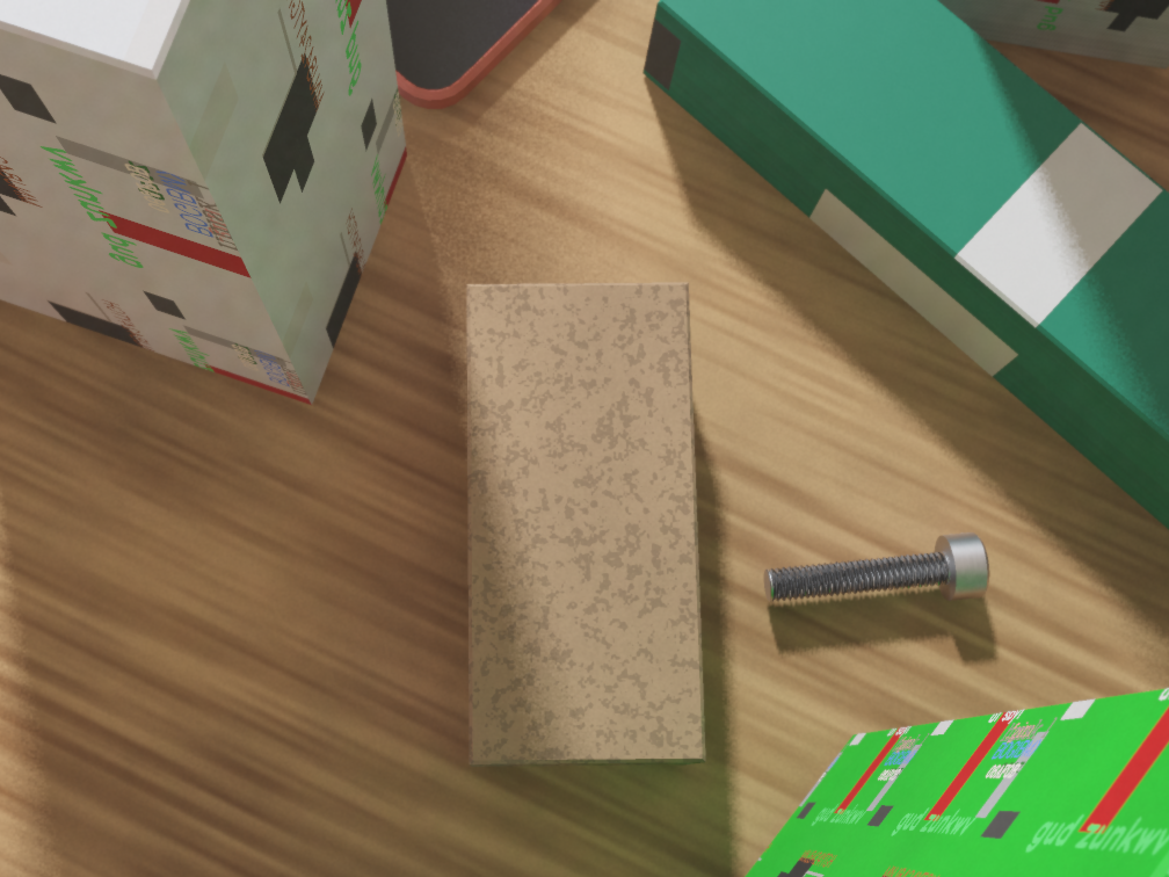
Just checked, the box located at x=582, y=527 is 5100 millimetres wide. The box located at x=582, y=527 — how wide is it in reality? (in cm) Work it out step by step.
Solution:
5100 millimetres can't be right, so I'll go by the picture.
Depth ≈ 31.7 cm
Opposite edges: (468, 525), (696, 523)
Apparent size = √((696 − 468)² + (525 − 523)²) = 228 px
Focal length ≈ 1480 px
Real size = depth × apparent size / focal length = 31.7 × 228 / 1480 = 4.9 cm
